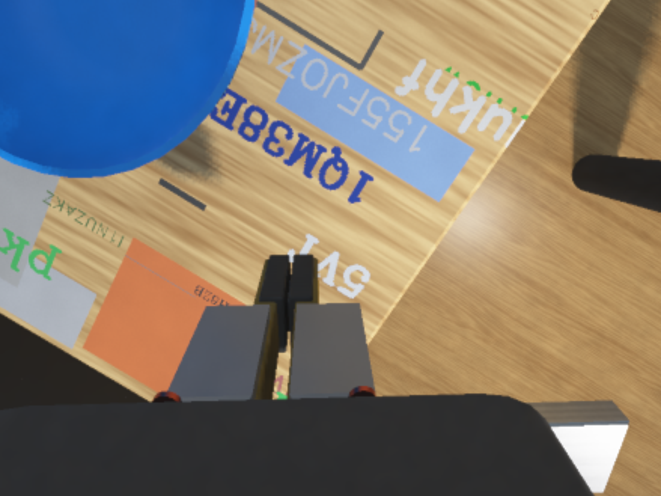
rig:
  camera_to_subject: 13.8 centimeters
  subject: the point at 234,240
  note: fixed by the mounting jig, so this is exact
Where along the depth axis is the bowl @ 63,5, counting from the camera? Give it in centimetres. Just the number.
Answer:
12.1
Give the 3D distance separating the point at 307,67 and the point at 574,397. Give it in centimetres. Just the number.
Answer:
91.2
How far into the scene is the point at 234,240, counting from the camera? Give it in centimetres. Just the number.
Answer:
13.8
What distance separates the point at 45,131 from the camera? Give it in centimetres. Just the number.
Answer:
11.8
